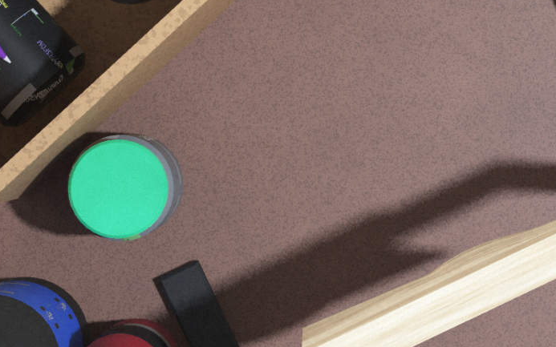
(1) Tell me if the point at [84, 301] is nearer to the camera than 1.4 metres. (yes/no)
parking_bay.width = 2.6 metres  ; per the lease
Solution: no
